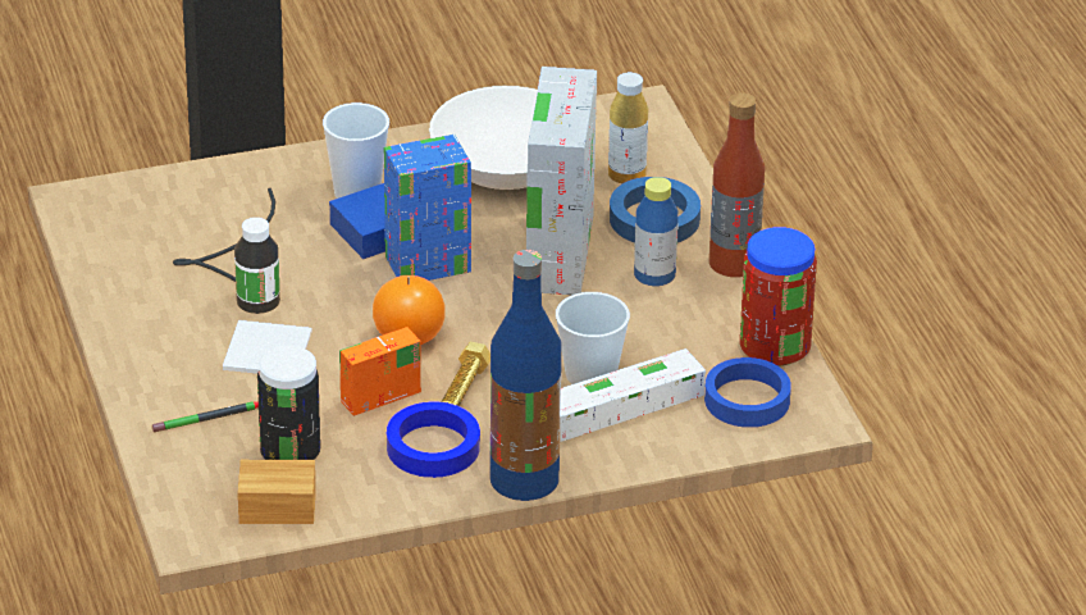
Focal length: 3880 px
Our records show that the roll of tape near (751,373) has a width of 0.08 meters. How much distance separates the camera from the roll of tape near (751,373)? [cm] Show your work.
True size ~ 8.0 cm (your figure)
Edge pixels: (705, 392), (789, 392)
Size in pixels = 789 - 705 = 84 px
Depth = focal length * true size / size in pixels = 3880 * 8.0 / 84 = 369.5 cm
